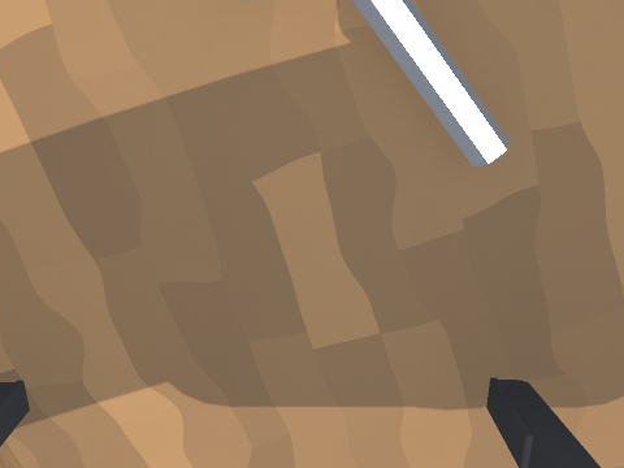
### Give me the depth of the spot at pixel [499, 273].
10.5 centimetres or so.

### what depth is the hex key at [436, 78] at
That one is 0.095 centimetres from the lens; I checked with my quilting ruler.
That 0.095 centimetres doesn't fit this picture. I'd estimate 8.6 centimetres.

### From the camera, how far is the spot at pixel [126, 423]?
Around 11.6 centimetres.

